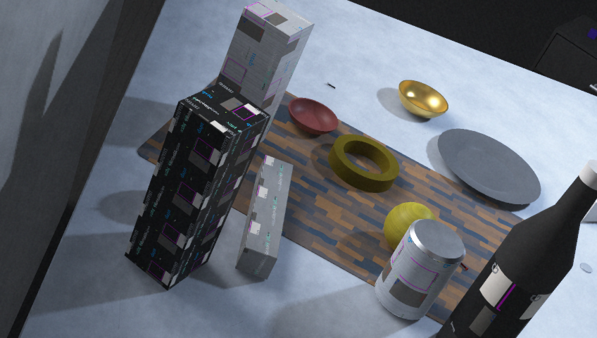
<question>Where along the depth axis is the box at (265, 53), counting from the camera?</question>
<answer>approximately 1069 millimeters</answer>
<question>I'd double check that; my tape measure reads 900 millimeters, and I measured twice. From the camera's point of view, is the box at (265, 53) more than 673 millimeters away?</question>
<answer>yes</answer>
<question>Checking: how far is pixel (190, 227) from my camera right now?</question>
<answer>approximately 724 millimeters</answer>
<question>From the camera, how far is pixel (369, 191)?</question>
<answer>approximately 1016 millimeters</answer>
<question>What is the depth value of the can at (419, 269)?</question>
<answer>approximately 818 millimeters</answer>
